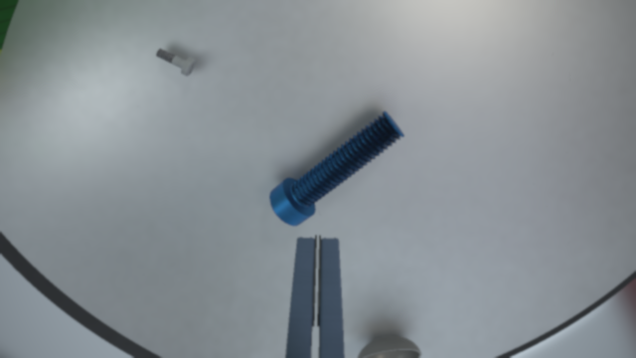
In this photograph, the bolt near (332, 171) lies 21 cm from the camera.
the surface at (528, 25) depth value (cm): 16
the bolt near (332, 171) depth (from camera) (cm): 21
